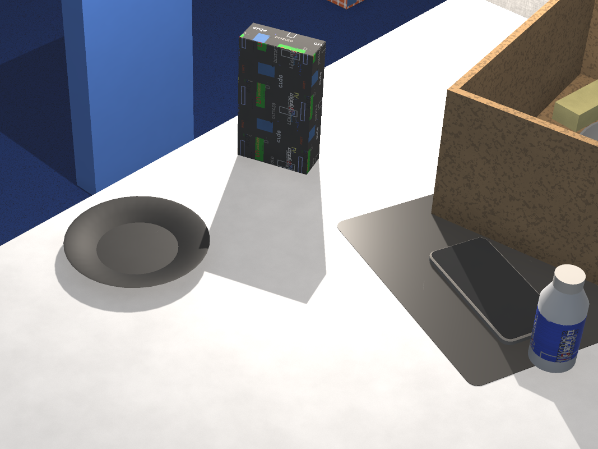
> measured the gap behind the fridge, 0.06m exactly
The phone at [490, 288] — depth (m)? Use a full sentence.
The camera sees the phone at [490, 288] at a depth of 1.39m.
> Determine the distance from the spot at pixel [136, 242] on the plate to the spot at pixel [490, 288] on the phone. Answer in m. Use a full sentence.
Going straight from the spot at pixel [136, 242] on the plate to the spot at pixel [490, 288] on the phone covers 0.39m.
